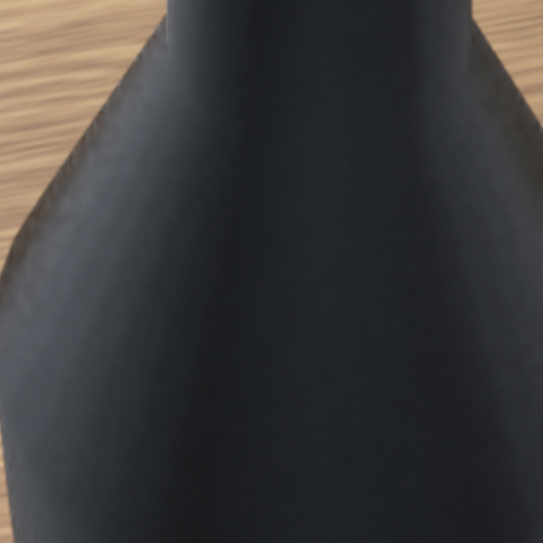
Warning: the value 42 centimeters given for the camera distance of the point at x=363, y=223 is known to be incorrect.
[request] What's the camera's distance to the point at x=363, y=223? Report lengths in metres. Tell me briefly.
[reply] Seen from the camera, the point at x=363, y=223 lies at a depth of 0.344 metres.
